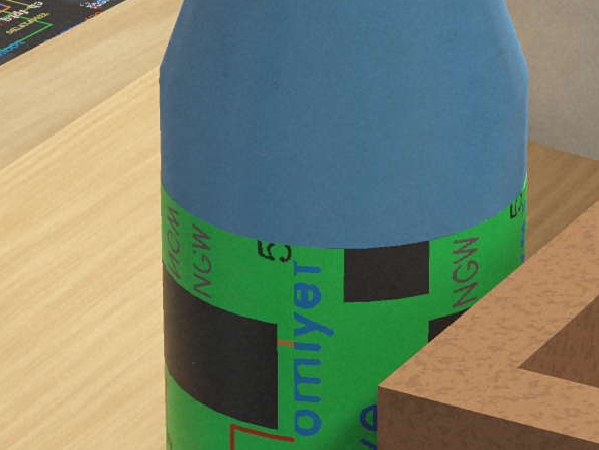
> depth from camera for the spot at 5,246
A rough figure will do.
about 0.6 m
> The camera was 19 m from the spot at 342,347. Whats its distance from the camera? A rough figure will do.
I think there's been a mix-up: it looks like 0.42 m, not 19 m.
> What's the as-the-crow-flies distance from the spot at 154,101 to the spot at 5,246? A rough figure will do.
about 0.07 m
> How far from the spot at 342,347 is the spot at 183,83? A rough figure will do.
about 0.04 m
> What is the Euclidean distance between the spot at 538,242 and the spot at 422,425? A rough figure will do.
about 0.21 m
